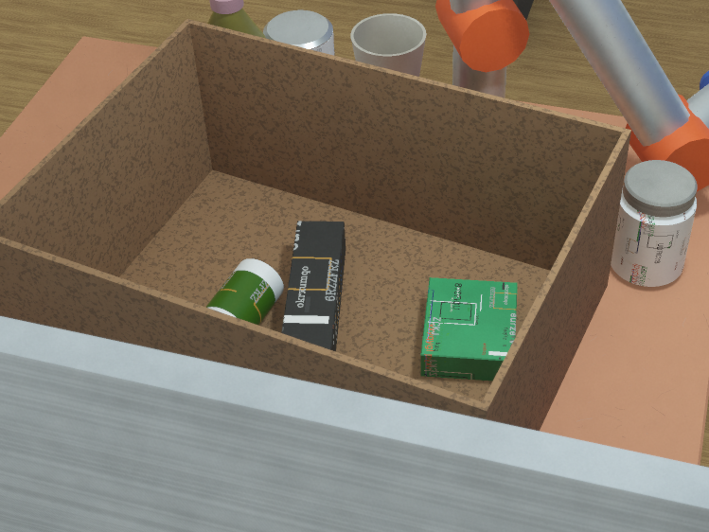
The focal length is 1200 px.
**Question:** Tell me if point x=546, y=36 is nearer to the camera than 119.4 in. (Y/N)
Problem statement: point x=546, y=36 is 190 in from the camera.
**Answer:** N

